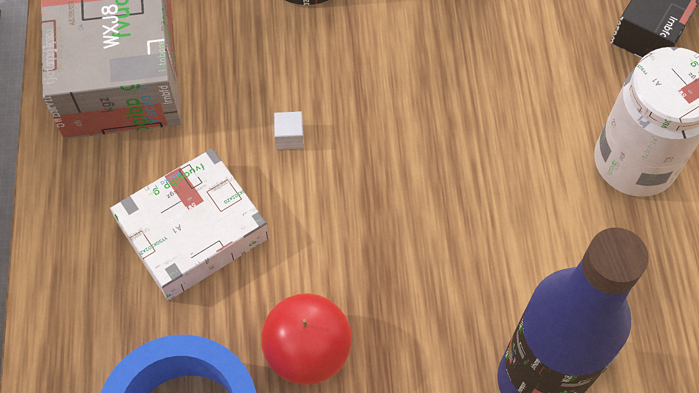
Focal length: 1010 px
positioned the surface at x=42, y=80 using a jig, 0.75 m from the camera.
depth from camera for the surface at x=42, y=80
0.75 m

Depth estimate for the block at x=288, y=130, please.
~0.783 m

